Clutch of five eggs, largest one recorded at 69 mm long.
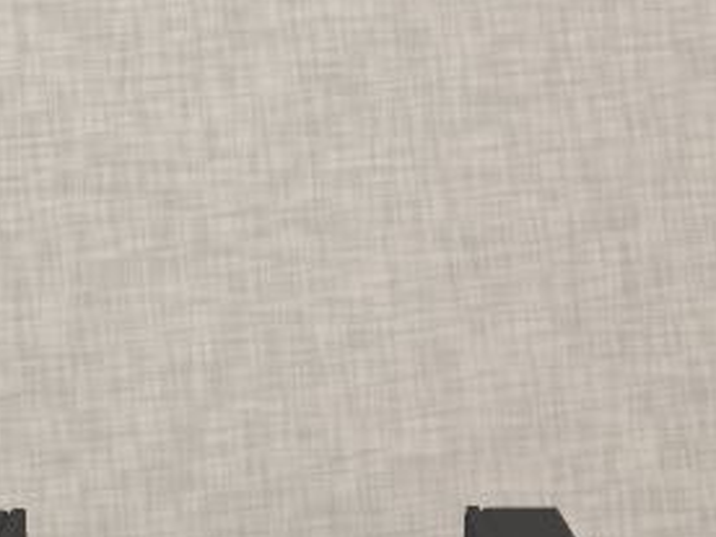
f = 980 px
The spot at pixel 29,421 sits 249 mm from the camera.
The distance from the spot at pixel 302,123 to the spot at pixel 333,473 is 92 mm.
